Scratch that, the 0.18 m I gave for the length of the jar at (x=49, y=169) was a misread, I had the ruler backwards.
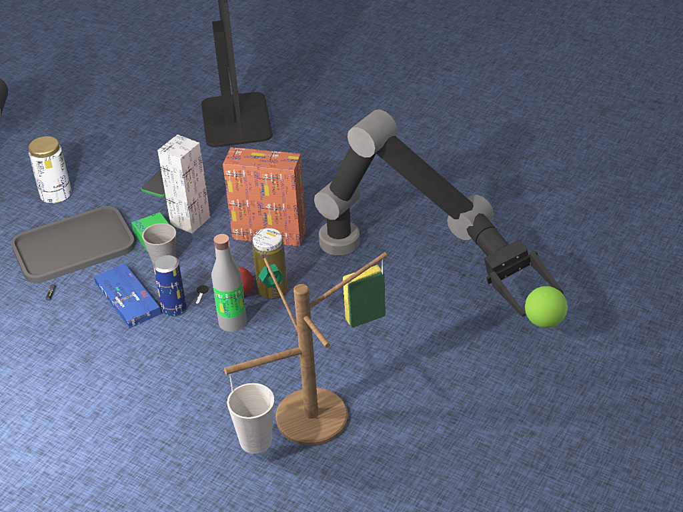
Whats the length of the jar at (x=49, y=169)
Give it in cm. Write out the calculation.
Distance from the camera: about 277.7 cm
Opposite edges: (41, 137), (57, 202)
Size in pixels = sqrt((57 - 41)^2 + (202 - 137)^2) = 67 px
Focal length: about 1170 px
True size = distance from the camera * size in pixels / focal length = 277.7 * 67 / 1170 = 15.9 cm
